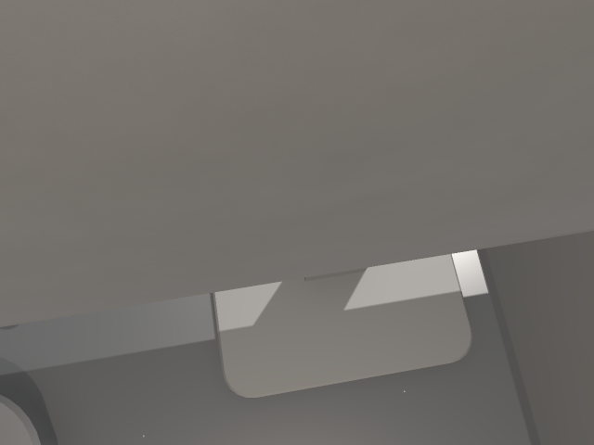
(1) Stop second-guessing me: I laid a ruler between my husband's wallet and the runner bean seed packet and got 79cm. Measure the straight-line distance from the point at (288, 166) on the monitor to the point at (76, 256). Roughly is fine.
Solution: 13cm.
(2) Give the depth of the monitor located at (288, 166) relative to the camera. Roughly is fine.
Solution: 20cm.
